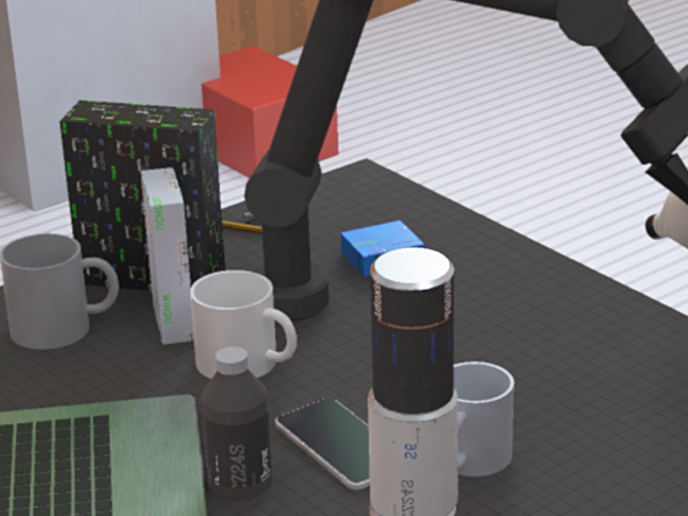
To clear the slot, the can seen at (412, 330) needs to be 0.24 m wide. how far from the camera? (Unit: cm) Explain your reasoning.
True size ≈ 6.4 cm
Endpoints: (372, 331), (452, 331)
Size in pixels = 452 − 372 = 80 px
Focal length ≈ 1770 px
Depth = focal length × true size ÷ size in pixels = 1770 × 6.4 ÷ 80 = 141.6 cm
